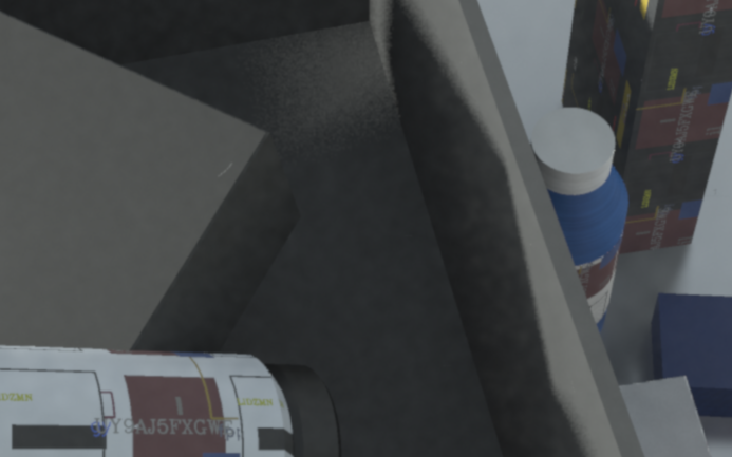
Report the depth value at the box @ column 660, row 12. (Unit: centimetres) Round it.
About 54 cm.
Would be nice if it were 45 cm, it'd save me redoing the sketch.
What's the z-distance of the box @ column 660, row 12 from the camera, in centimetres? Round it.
About 54 cm.
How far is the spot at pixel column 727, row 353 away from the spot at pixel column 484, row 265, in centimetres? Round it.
About 11 cm.
